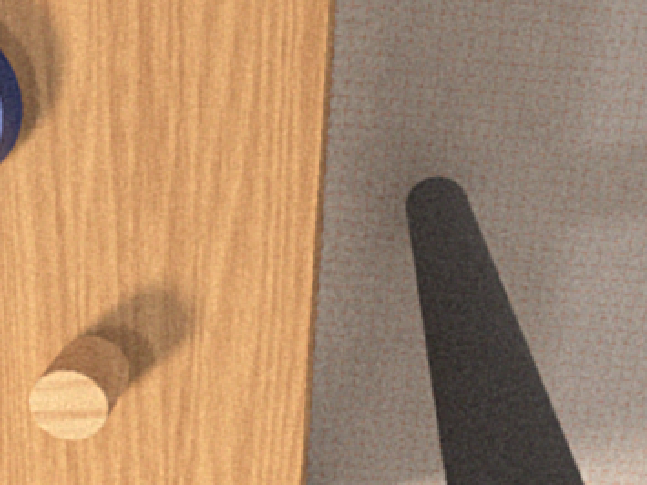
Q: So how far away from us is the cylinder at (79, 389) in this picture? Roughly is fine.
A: That's 33 cm.
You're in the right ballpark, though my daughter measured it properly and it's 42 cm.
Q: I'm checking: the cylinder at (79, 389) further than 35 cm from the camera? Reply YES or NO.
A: YES
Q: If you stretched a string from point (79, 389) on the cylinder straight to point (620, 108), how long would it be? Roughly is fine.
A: It comes to 118 cm.
